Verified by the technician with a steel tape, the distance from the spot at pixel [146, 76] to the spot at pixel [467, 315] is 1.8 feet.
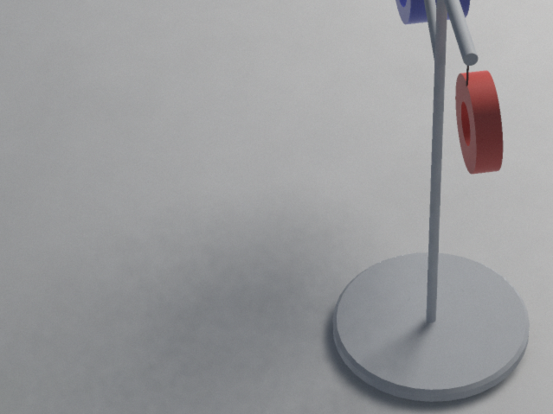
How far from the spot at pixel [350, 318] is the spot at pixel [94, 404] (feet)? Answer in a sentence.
Between the spot at pixel [94, 404] and the spot at pixel [350, 318], the distance is 0.9 feet.

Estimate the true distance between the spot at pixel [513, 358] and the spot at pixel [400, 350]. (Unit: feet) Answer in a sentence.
The segment joining the spot at pixel [513, 358] and the spot at pixel [400, 350] has a length of 0.4 feet.

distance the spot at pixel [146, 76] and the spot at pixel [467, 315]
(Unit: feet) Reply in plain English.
Straight-line distance, the spot at pixel [146, 76] to the spot at pixel [467, 315]: 1.8 feet.

